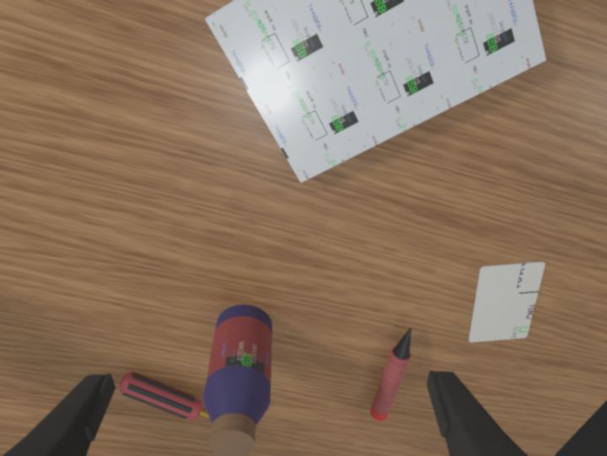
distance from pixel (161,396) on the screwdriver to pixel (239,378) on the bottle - 138 mm
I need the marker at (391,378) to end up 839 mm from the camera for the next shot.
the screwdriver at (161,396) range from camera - 412 mm
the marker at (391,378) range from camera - 412 mm
